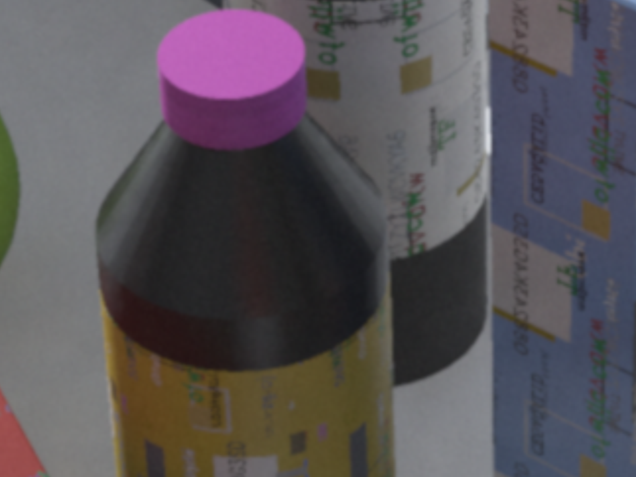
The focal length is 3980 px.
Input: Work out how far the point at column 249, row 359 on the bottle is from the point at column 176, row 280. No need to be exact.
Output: It comes to 2 cm.
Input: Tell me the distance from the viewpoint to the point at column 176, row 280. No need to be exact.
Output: I'd say 82 cm.
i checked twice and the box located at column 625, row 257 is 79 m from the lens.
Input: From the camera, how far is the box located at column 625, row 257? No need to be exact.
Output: It looks closer to 79 cm, so I'd double-check that 79 m.
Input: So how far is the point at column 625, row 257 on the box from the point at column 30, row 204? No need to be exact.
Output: approx 26 cm
